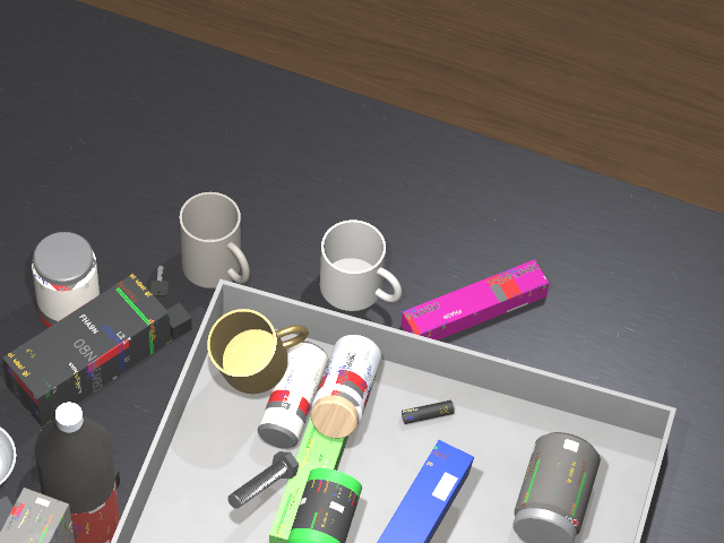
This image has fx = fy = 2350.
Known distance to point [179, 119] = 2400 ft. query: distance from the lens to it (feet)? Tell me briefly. That 2400 ft doesn't fit this picture. I'd estimate 10.6 ft.
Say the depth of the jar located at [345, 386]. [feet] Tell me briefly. Maybe 9.5 ft.
